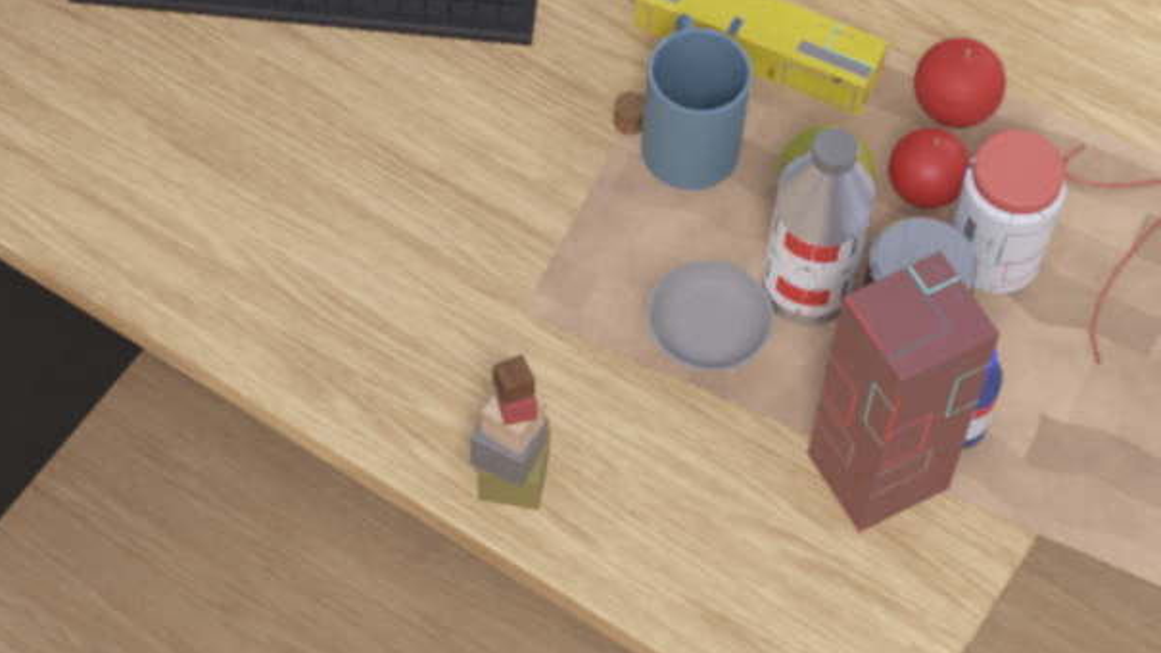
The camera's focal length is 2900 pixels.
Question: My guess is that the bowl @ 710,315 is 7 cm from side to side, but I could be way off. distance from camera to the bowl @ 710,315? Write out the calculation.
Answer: Real size ≈ 8.9 cm
Edges: (647, 316), (772, 316)
Size in pixels = 772 - 647 = 125 px
Depth = focal length * real size / size in pixels = 2900 * 8.9 / 125 = 206.5 cm
